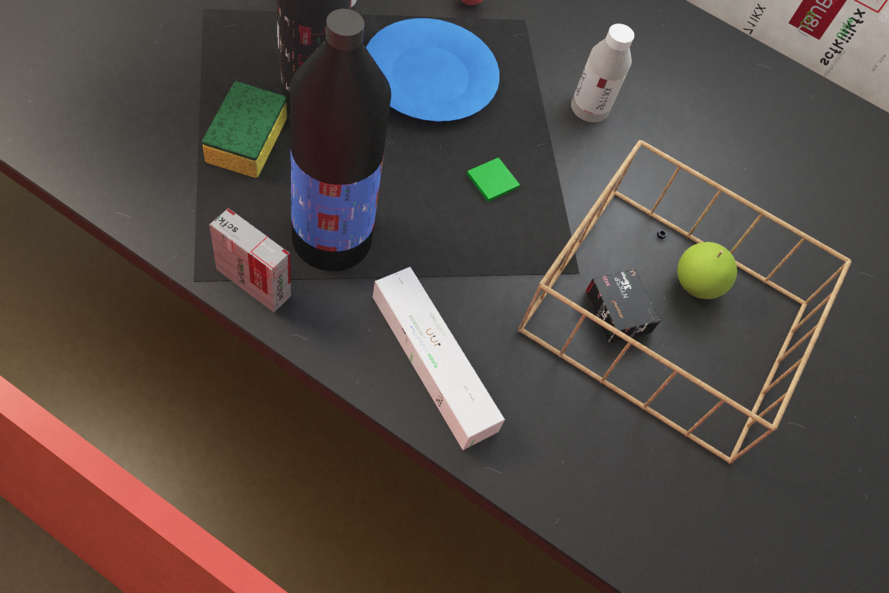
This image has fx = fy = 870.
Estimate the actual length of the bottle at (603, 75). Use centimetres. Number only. 12.9
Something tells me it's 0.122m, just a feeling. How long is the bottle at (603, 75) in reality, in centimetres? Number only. 12.9
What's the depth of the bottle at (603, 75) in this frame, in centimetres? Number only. 103.1
